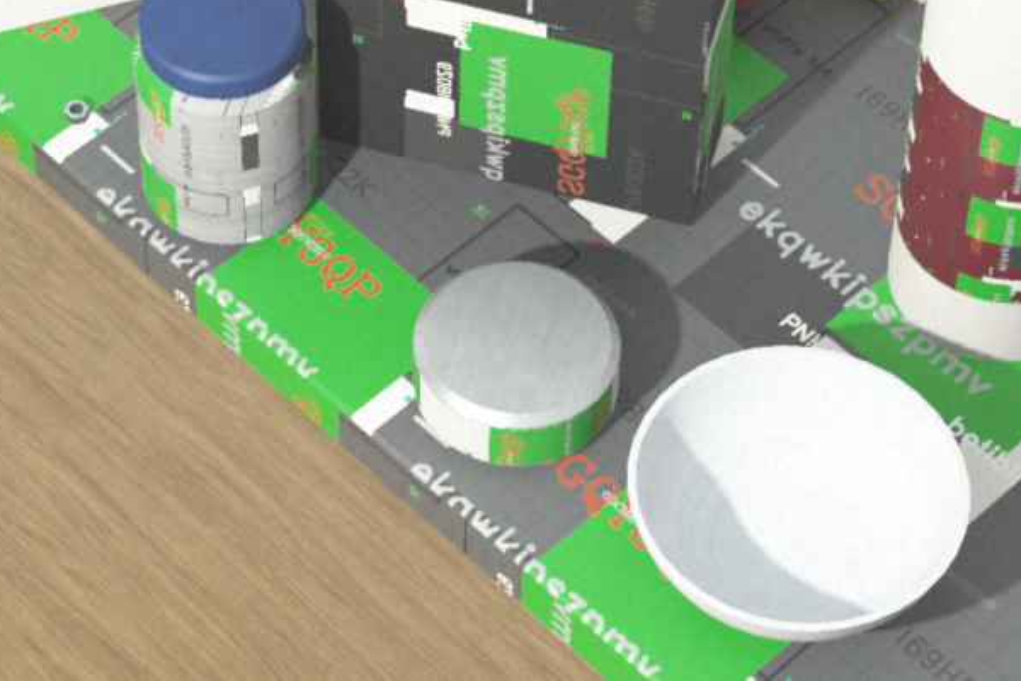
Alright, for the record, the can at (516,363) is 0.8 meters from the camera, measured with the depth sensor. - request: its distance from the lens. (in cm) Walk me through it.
Distance: about 80.0 cm (as stated)
No estimate is needed, so the answer is 80.0 cm.
